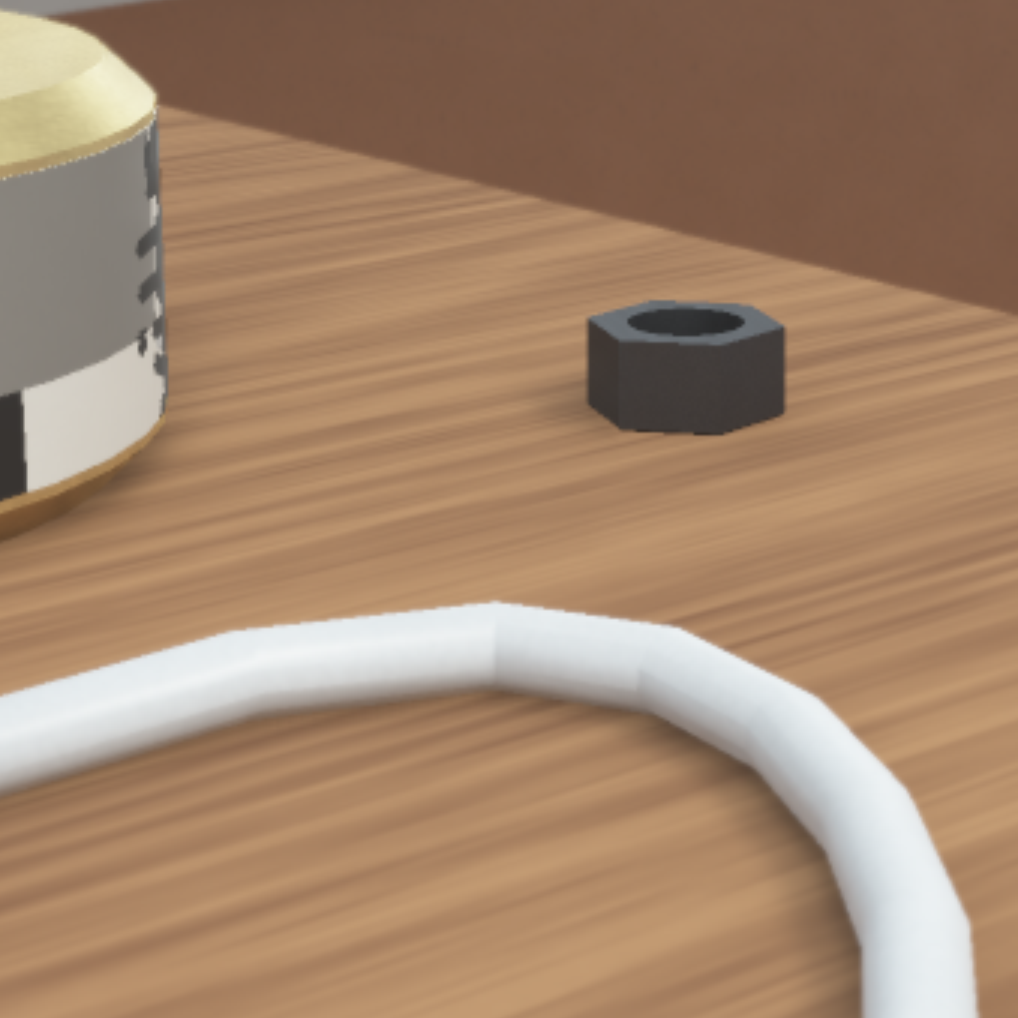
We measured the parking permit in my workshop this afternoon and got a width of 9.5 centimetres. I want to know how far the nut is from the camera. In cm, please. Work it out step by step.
Real size: about 1.8 cm
Edges: (590, 367), (785, 367)
Size in pixels = 785 - 590 = 195 px
Focal length: about 3200 px
Depth = focal length * real size / size in pixels = 3200 * 1.8 / 195 = 29.5 cm
